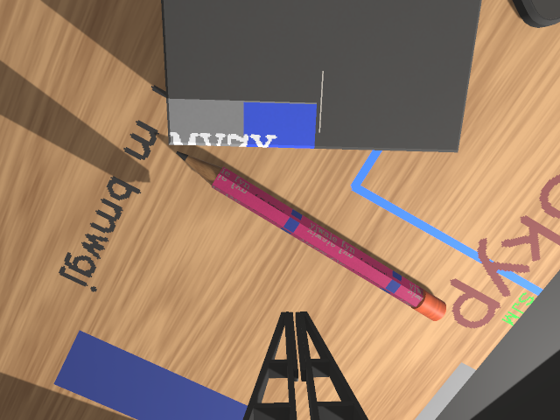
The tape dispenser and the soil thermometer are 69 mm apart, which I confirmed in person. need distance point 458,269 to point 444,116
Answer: The segment joining point 458,269 and point 444,116 has a length of 107 mm.
